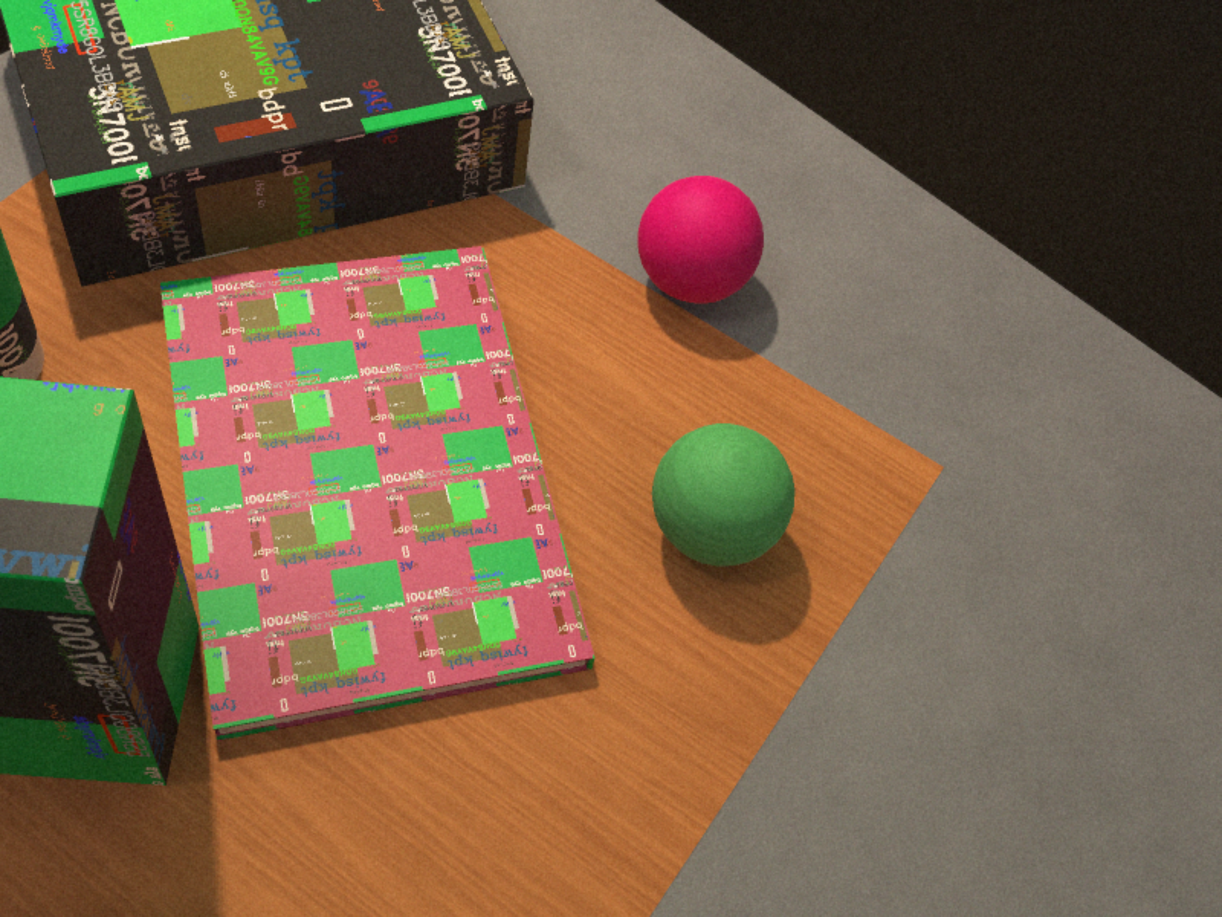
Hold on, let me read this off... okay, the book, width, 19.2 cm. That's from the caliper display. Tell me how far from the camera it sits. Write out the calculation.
Actual size = 19.2 cm (from the question)
Edges: (189, 511), (537, 445)
Apparent size = sqrt((537 - 189)^2 + (511 - 445)^2) = 354 px
Focal length: about 1390 px
Distance = focal length * actual size / apparent size = 1390 * 19.2 / 354 = 75.4 cm
